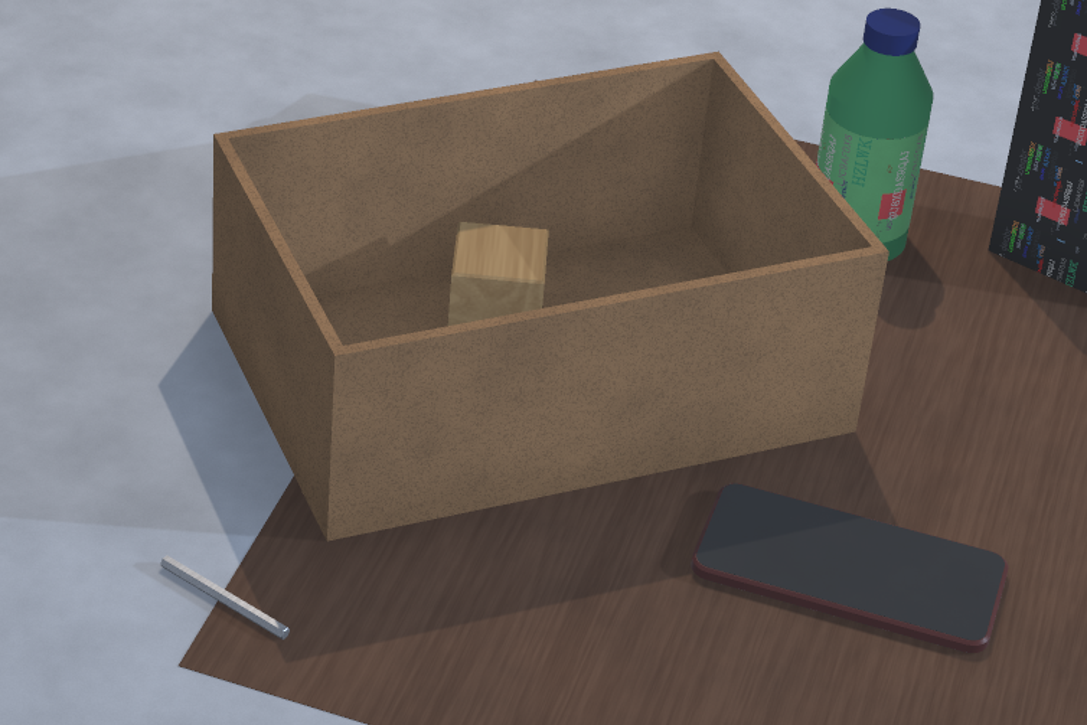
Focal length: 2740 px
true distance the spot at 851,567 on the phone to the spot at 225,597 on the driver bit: 0.31 m
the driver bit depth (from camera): 1.35 m
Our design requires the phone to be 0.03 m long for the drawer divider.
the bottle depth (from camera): 1.54 m
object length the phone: 0.15 m
